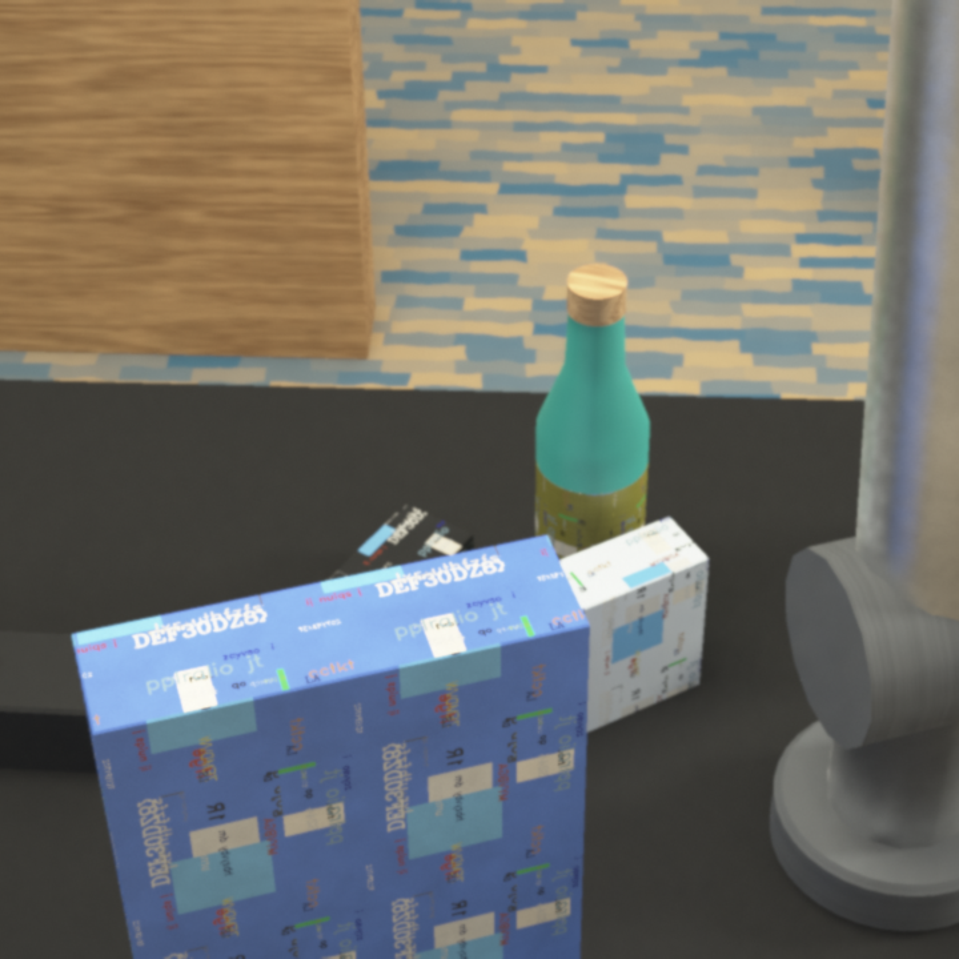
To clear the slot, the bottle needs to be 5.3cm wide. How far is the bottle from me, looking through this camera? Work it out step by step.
Physical size ≈ 5.5 cm
Edge pixels: (541, 410), (646, 414)
Size in the image = √((646 - 541)² + (414 - 410)²) = 105 px
Focal length ≈ 2160 px
Depth = focal length × physical size / size in the image = 2160 × 5.5 / 105 = 113.1 cm
